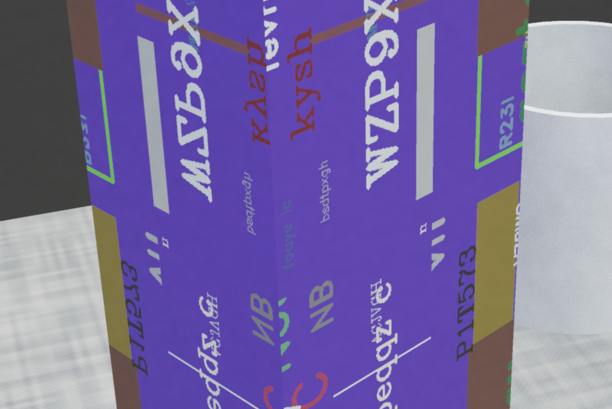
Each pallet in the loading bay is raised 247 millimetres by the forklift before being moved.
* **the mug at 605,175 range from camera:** 452 millimetres
